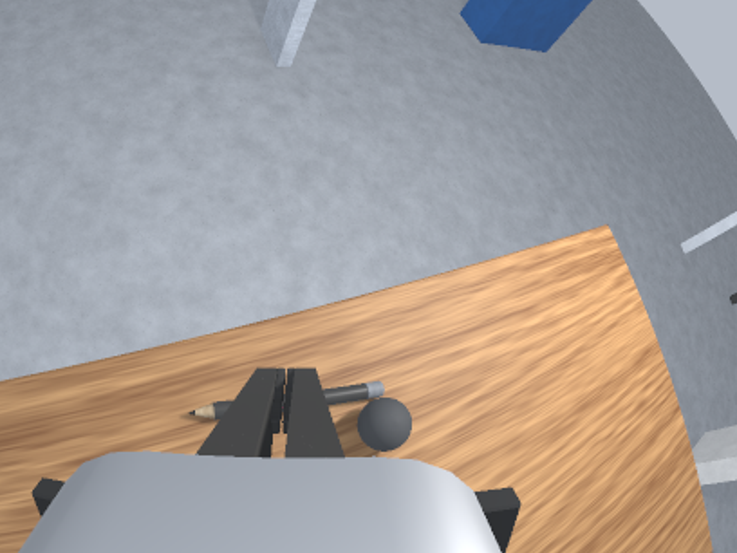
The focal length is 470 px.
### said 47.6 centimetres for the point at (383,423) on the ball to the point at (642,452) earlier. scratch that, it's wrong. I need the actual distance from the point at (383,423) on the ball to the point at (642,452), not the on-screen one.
35.6 centimetres.

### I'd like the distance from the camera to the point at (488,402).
39.5 centimetres.

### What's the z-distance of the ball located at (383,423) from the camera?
31 centimetres.

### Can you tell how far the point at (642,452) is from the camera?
45.6 centimetres.

